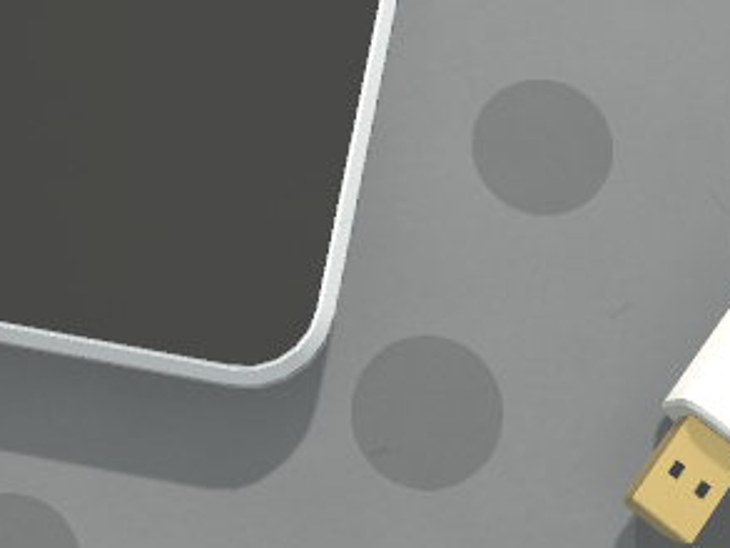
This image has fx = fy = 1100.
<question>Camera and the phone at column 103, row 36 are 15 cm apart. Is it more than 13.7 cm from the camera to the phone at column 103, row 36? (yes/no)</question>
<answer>yes</answer>
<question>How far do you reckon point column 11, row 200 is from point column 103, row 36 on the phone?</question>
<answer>I get 2.6 cm.</answer>
